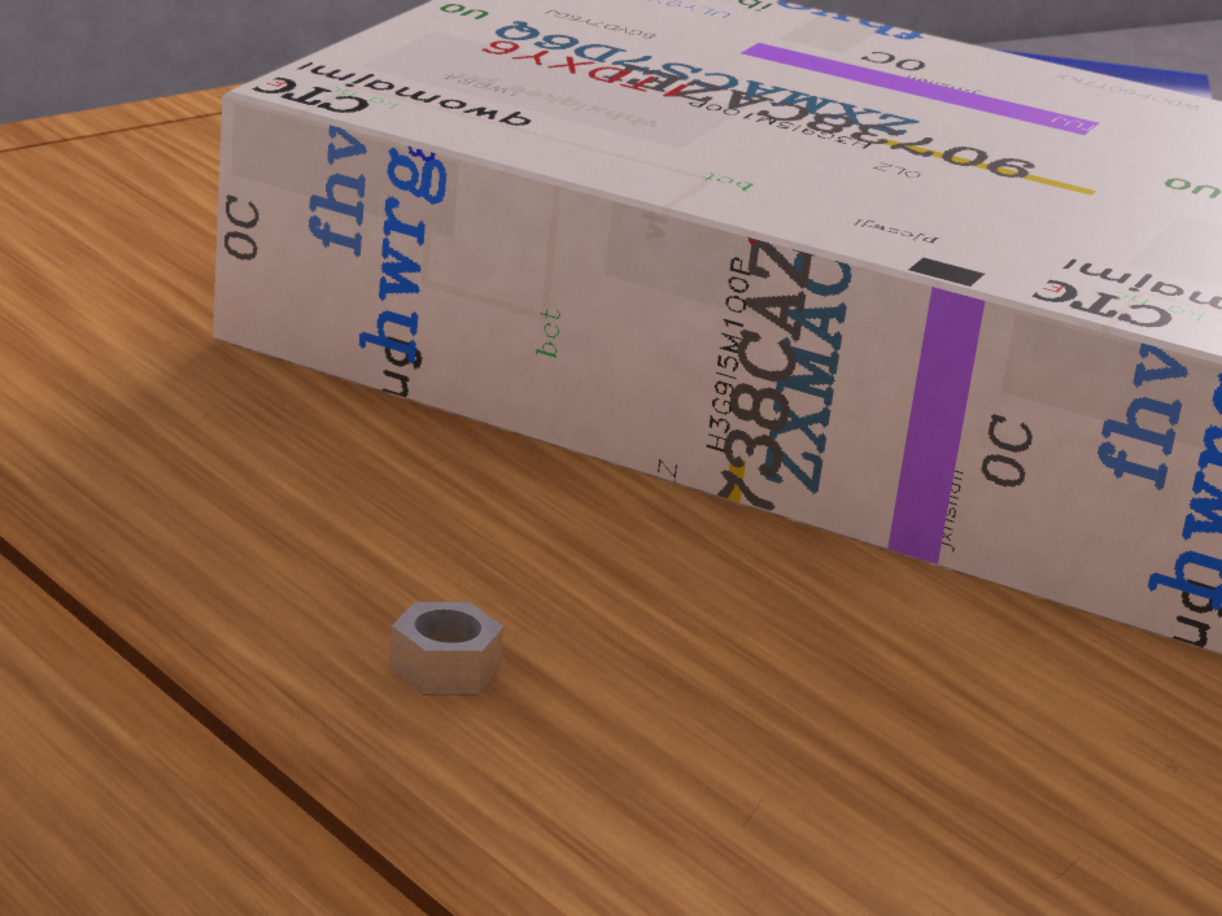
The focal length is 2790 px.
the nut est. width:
14 millimetres
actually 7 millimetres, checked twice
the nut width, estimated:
7 millimetres
